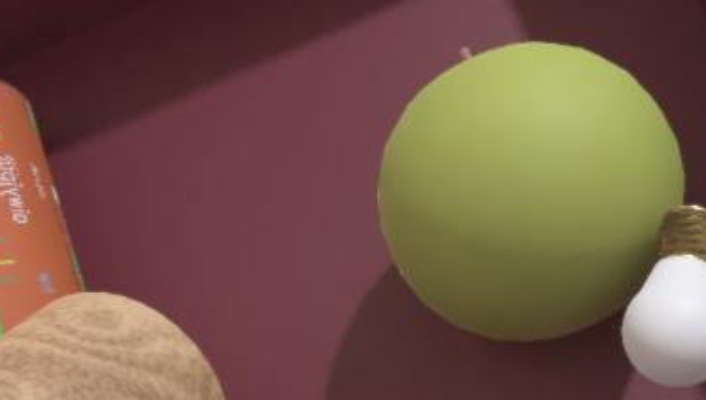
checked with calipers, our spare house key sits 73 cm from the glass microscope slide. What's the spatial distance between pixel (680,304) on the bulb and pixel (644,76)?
~11.4 cm
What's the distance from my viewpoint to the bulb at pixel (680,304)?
~28.7 cm
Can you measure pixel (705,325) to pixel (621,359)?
~7.1 cm
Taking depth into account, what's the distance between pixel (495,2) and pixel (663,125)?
~10 cm
